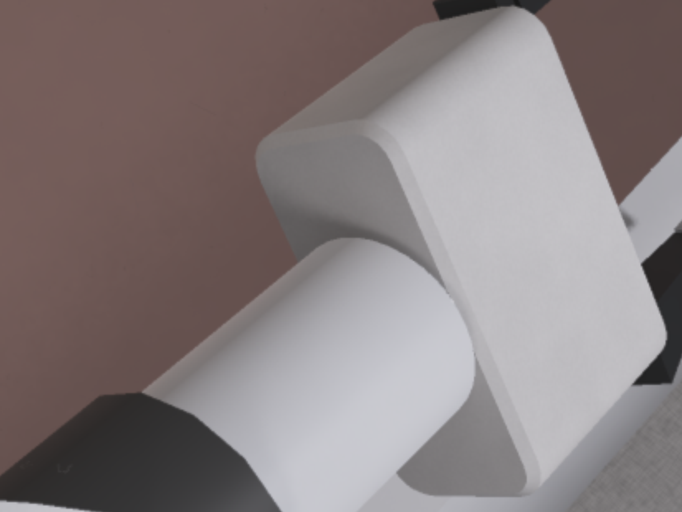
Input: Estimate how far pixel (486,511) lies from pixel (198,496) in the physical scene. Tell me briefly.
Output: Around 0.37 m, point to point.
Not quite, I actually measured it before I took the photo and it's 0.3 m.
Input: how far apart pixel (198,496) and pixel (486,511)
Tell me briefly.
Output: 0.3 m
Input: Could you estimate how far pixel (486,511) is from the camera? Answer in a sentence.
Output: That's 0.56 m.
